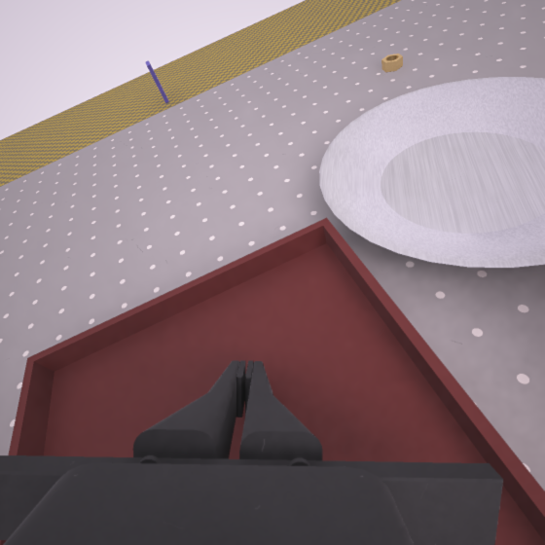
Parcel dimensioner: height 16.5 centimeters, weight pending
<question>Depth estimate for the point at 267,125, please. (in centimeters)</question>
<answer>30.3 centimeters.</answer>
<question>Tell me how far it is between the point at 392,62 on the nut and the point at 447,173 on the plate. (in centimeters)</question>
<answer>16.5 centimeters</answer>
